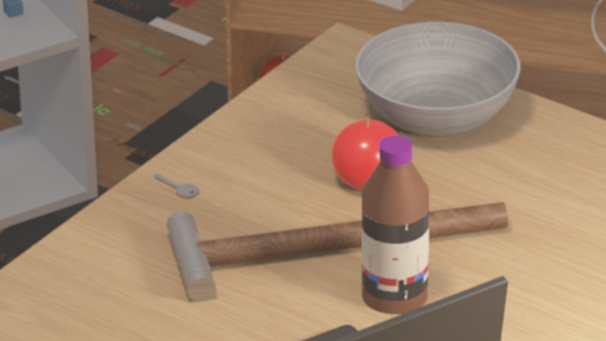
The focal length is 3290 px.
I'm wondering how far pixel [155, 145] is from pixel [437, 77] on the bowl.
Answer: Close to 1.53 metres.
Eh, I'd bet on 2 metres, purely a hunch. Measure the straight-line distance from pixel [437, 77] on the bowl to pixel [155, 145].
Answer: Around 1.53 metres.
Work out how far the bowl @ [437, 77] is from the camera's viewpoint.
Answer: The bowl @ [437, 77] sits about 3.3 metres away.
